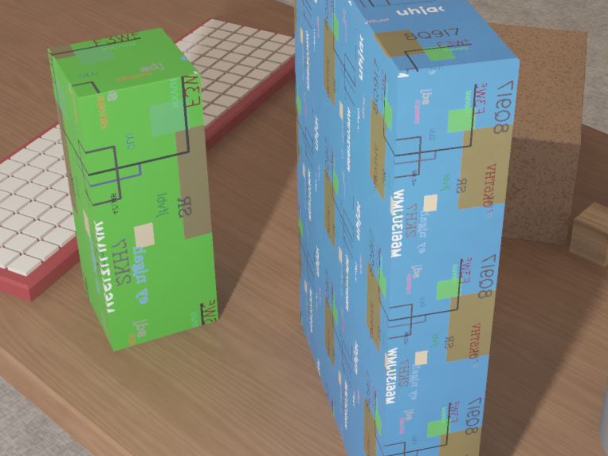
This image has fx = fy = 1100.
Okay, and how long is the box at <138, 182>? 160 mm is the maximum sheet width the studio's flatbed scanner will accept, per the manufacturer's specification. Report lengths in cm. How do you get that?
Depth ≈ 69.9 cm
Edges: (119, 35), (166, 335)
Span in pixels = √((166 − 119)² + (335 − 35)²) = 304 px
Actual span = depth × span in pixels / focal length = 69.9 × 304 / 1100 = 19.3 cm
